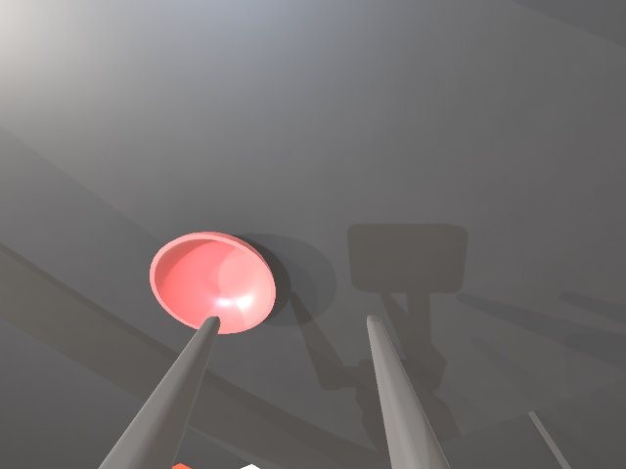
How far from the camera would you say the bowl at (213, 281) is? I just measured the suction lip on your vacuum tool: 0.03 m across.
0.207 m.
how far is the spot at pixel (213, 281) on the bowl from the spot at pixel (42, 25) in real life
0.166 m.
